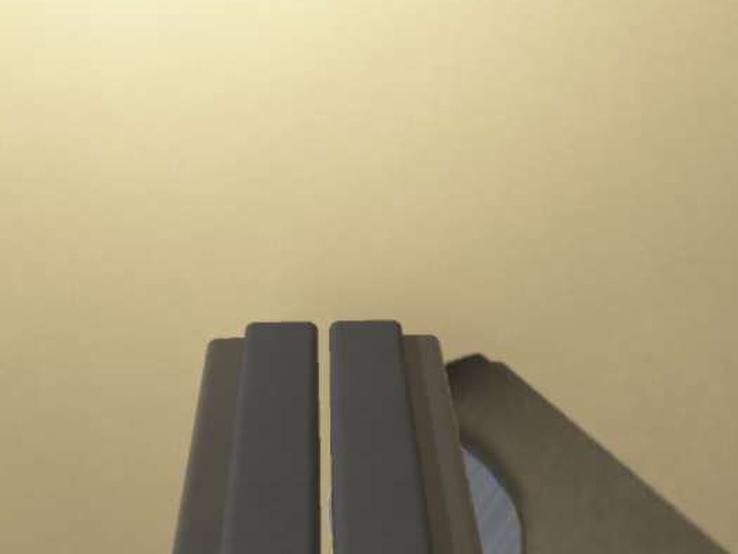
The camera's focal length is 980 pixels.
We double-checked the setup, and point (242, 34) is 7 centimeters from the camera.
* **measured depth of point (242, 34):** 7 centimeters.
